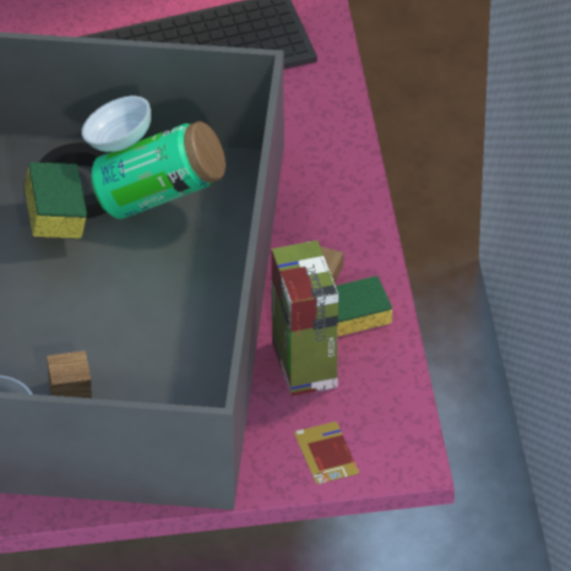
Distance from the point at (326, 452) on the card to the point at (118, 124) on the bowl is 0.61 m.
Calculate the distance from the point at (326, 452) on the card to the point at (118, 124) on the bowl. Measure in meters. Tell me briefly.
The stated value is 0.61 m.

